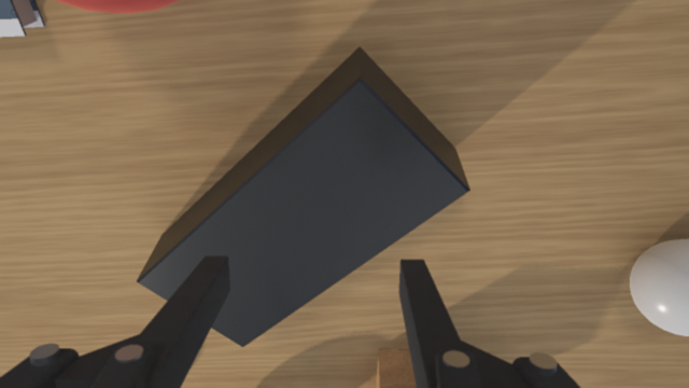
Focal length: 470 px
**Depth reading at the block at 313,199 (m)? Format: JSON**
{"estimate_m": 0.16}

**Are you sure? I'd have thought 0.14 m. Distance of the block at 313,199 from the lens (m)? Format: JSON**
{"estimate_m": 0.16}

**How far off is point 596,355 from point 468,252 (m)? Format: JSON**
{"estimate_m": 0.1}

